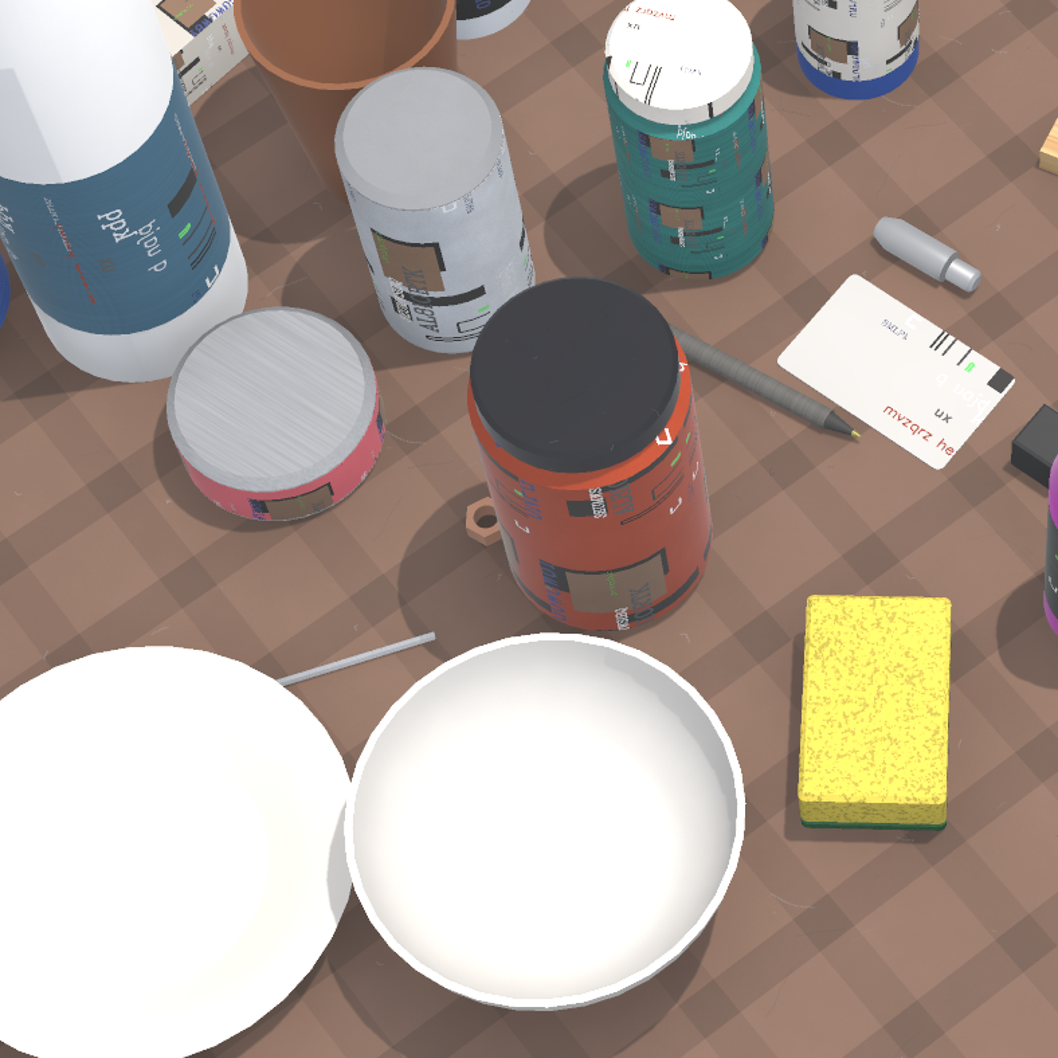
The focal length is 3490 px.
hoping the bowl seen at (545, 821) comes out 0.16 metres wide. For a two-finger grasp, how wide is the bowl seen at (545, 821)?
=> 0.15 metres
